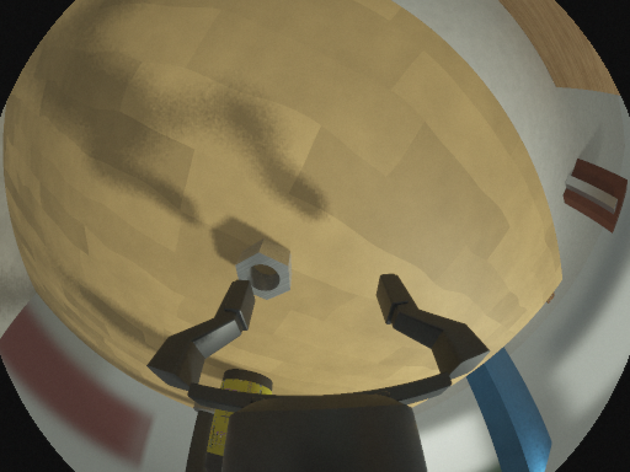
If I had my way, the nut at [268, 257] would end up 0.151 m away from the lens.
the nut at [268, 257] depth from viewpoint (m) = 0.115
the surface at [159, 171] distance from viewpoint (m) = 0.104
